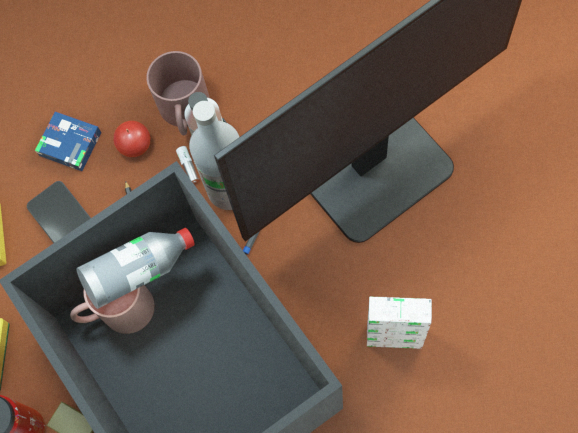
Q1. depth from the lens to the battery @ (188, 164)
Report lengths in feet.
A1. approx. 5.2 feet

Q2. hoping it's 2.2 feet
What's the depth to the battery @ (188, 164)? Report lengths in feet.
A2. approx. 5.2 feet

